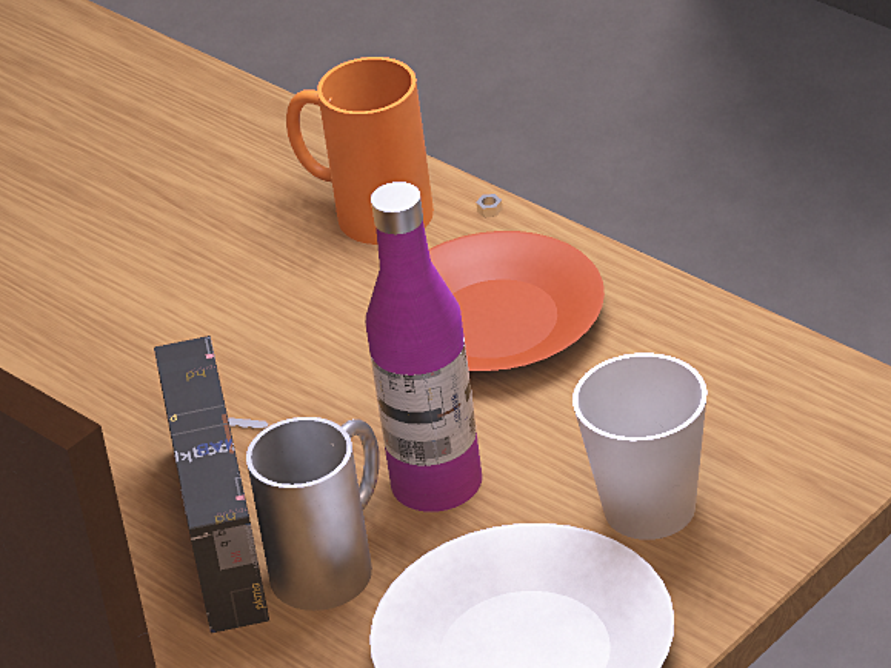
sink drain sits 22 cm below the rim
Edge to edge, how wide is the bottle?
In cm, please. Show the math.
Depth ≈ 195.6 cm
Endpoints: (369, 353), (464, 340)
Apparent size = √((464 - 369)² + (353 - 340)²) = 96 px
Focal length ≈ 3150 px
Real size = depth · apparent size / focal length = 195.6 · 96 / 3150 = 6.0 cm
